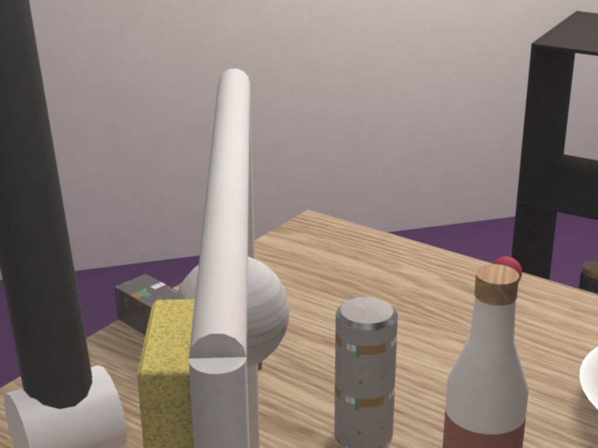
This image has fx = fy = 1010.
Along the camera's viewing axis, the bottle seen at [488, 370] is 28.5in out.
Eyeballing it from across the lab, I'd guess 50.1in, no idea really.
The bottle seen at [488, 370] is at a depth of 28.5in.
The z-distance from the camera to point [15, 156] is 27.1in.
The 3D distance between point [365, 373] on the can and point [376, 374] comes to 0.4in.
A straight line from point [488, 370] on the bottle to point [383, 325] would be 5.4in long.
